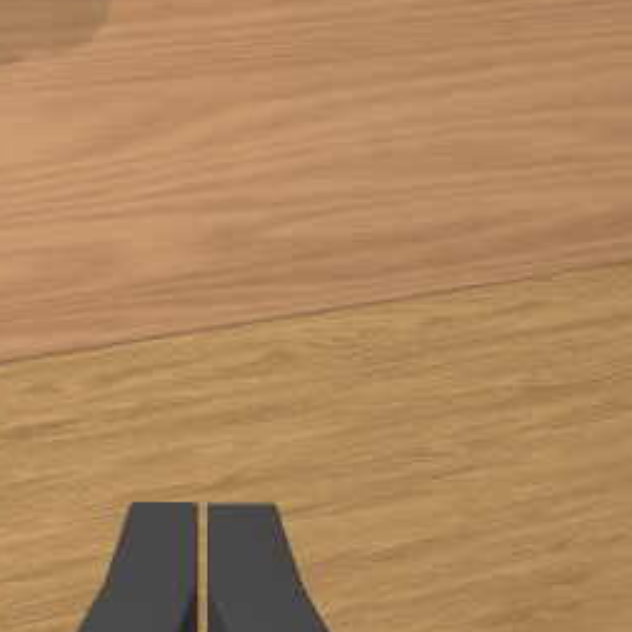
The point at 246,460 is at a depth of 1.456 m.
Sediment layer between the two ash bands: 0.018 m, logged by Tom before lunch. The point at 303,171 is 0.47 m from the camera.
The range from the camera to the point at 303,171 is 0.47 m.
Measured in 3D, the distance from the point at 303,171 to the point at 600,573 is 1.329 m.
